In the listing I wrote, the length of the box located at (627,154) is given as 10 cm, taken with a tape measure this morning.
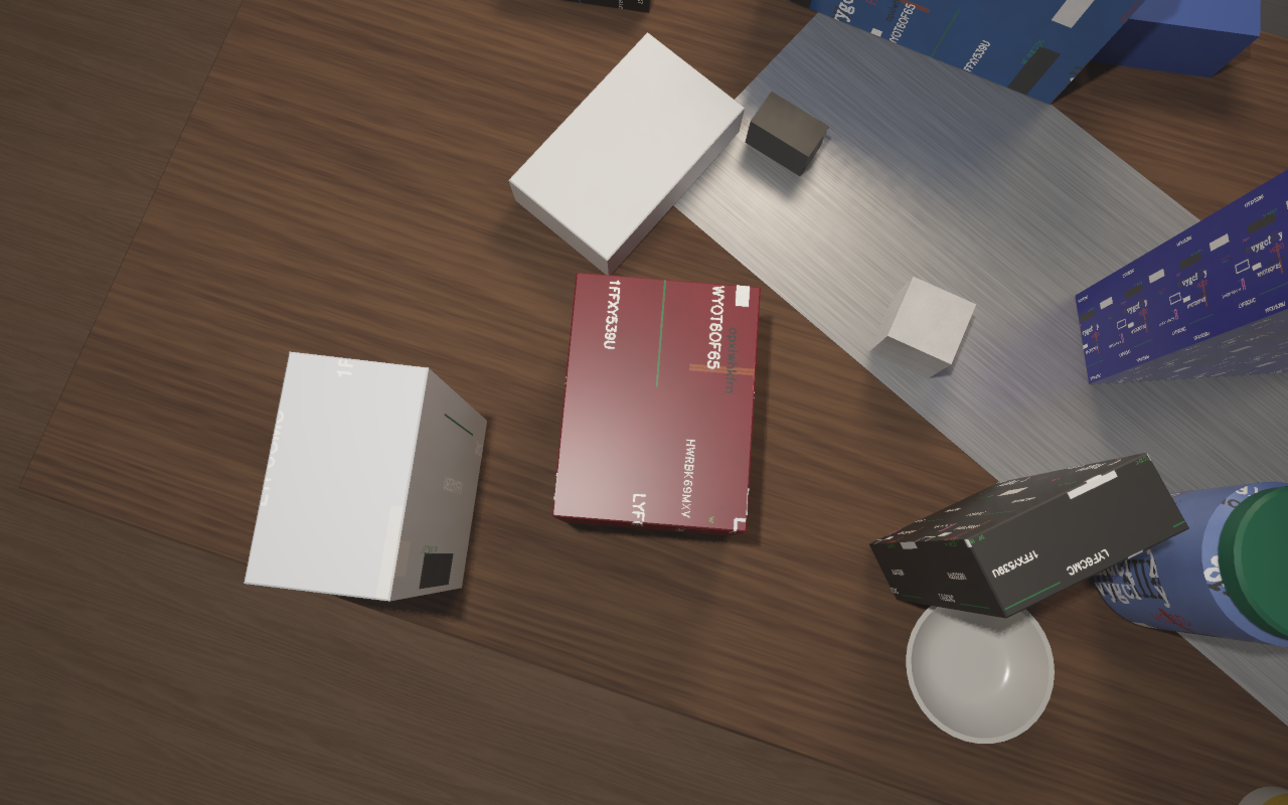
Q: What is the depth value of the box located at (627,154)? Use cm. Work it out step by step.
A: Real span = 10.0 cm (your figure)
Edges: (555, 232), (698, 72)
Apparent span = √((698 - 555)² + (232 - 72)²) = 215 px
Focal length ≈ 850 px
Depth = focal length × real span / apparent span = 850 × 10.0 / 215 = 39.5 cm
